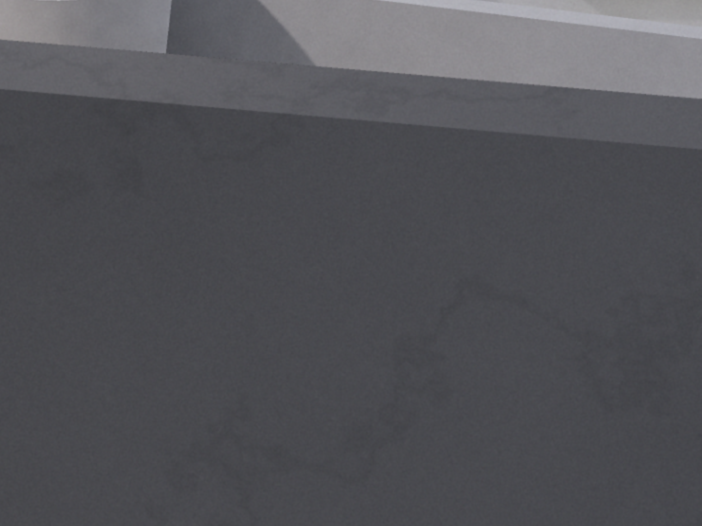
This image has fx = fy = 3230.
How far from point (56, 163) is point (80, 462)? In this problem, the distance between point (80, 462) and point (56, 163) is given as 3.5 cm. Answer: 3.5 cm
